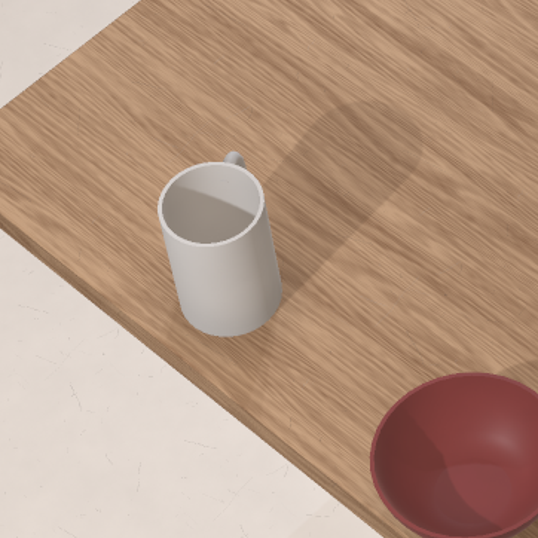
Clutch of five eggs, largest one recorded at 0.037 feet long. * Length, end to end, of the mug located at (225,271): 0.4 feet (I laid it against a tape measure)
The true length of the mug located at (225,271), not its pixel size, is 0.4 feet.
